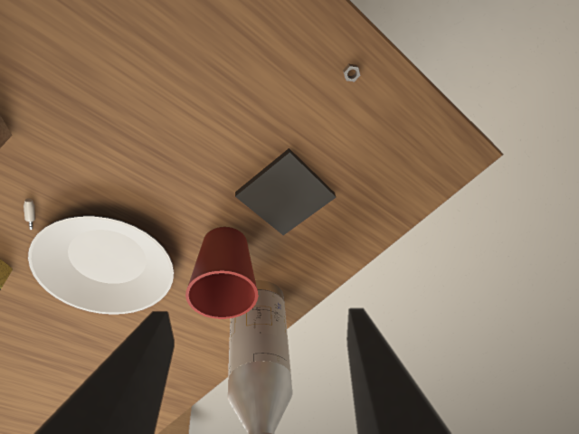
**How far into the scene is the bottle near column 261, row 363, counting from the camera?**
441mm

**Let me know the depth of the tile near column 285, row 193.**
442mm

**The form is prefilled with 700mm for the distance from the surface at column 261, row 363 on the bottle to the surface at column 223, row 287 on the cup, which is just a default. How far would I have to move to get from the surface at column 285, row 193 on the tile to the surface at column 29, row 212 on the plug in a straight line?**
260mm

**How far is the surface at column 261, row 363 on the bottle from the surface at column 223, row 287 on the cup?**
91mm

